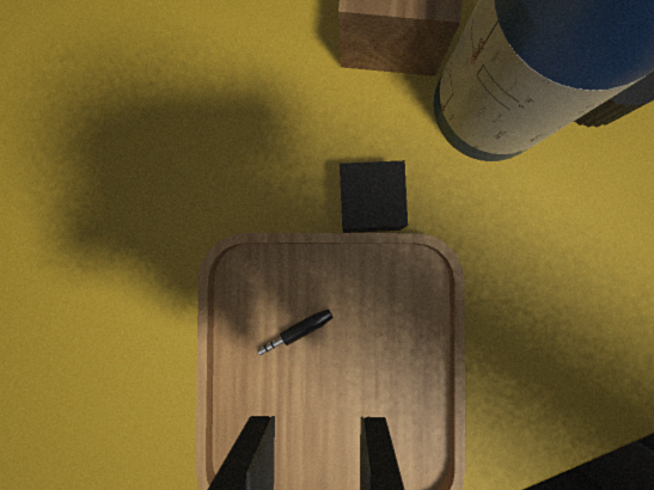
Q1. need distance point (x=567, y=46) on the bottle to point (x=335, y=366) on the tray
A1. 16 centimetres

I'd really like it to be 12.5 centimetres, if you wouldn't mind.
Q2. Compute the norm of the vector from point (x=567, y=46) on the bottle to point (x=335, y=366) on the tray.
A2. 16 centimetres

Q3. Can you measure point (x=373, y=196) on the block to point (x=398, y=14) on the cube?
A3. 7.2 centimetres

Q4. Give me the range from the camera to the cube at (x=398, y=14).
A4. 16.6 centimetres

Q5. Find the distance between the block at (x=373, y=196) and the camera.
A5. 18.3 centimetres

